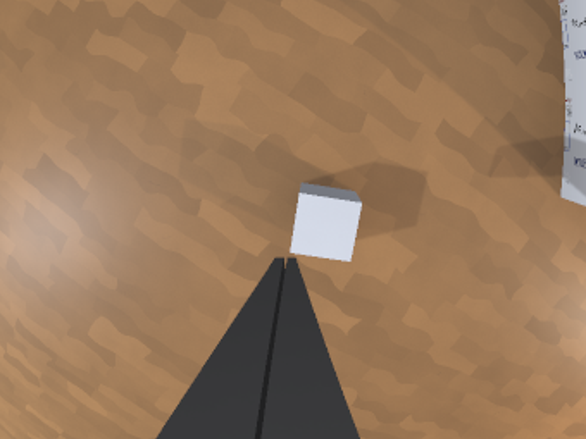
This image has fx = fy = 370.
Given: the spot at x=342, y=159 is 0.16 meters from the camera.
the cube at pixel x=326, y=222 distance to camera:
0.14 meters
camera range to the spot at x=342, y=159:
0.16 meters
